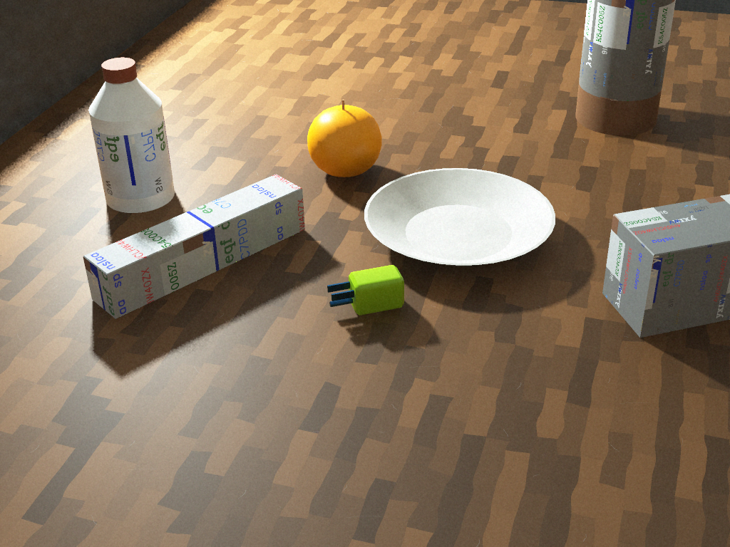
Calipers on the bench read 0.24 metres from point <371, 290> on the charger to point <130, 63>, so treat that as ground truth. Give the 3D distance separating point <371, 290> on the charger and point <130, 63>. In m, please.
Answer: 0.24 metres
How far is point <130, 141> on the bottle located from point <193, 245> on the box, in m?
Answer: 0.107 metres
